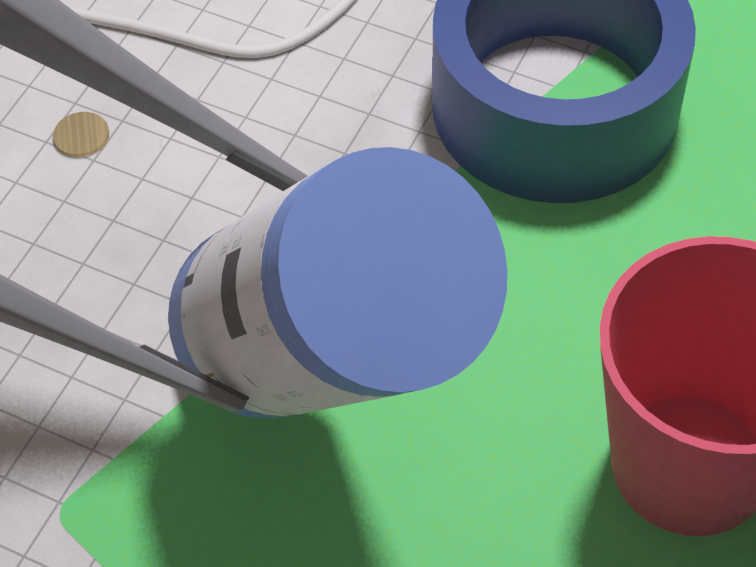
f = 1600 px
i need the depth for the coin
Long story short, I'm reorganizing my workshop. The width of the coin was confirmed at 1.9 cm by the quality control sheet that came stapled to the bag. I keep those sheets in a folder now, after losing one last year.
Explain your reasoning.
True size = 1.9 cm (from the question)
Edges: (53, 134), (109, 134)
Size in pixels = 109 − 53 = 56 px
Depth = focal length × true size ÷ size in pixels = 1600 × 1.9 ÷ 56 = 54.3 cm
